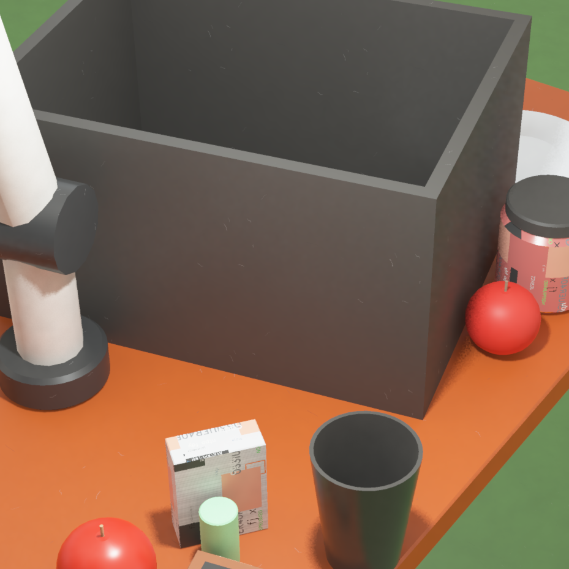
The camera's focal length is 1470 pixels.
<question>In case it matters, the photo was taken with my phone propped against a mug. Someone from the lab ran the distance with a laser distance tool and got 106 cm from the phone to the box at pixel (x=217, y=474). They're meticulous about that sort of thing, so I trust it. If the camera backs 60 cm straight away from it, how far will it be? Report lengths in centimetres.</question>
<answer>166</answer>
